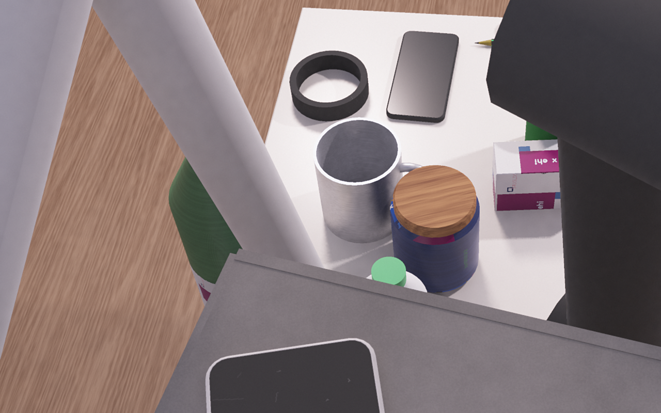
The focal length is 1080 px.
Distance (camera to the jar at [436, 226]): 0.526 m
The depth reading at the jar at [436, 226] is 0.526 m.
